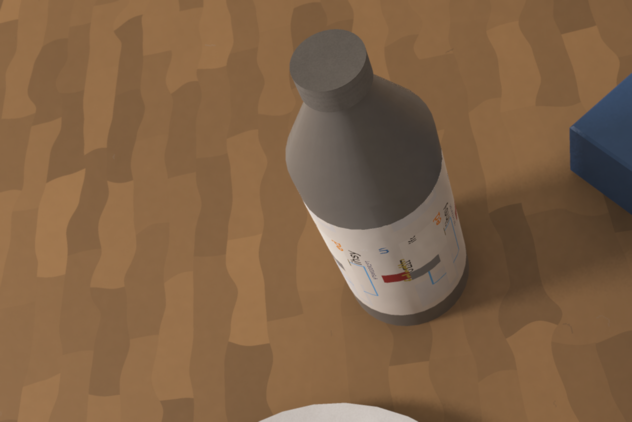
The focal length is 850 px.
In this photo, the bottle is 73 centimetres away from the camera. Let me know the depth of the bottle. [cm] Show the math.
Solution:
Depth ~ 73.0 cm (from the question)
So the depth is 73.0 cm.
